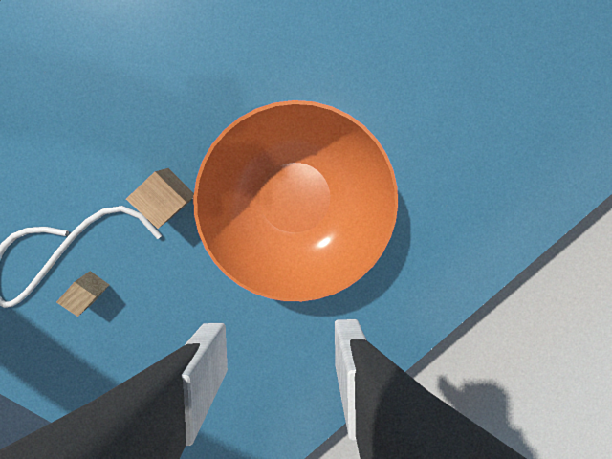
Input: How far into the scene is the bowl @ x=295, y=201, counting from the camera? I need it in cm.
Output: roughly 35.5 cm
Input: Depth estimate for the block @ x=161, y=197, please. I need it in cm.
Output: roughly 30.7 cm
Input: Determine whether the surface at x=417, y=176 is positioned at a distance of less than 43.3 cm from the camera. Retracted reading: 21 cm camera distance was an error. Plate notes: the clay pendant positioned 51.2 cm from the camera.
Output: yep
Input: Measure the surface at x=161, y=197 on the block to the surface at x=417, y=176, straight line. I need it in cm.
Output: roughly 27.4 cm
